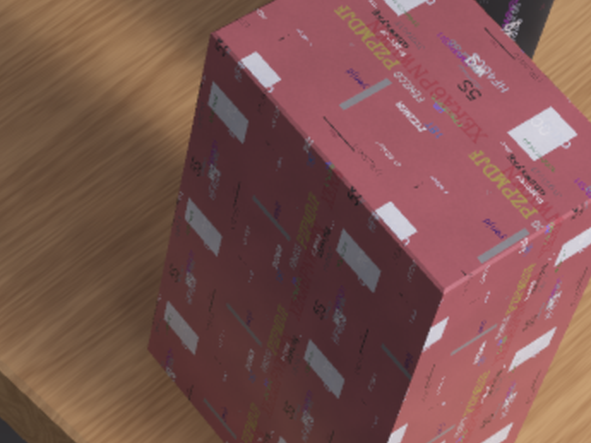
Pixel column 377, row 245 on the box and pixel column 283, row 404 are 10 centimeters apart.
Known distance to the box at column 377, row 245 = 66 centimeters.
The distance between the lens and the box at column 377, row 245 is 66 centimeters.
